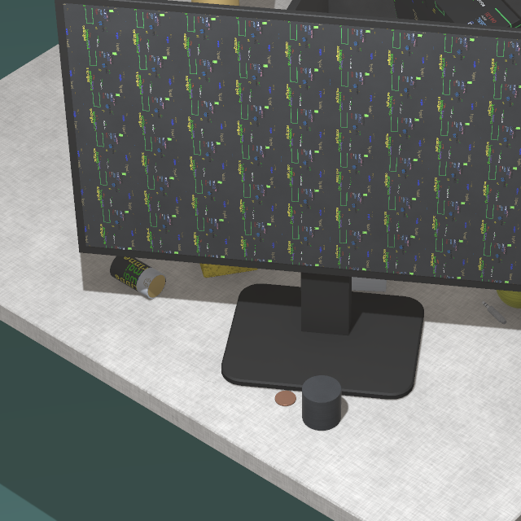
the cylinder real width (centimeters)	4
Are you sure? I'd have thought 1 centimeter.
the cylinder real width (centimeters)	4
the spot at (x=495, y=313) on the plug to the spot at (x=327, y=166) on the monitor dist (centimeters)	33
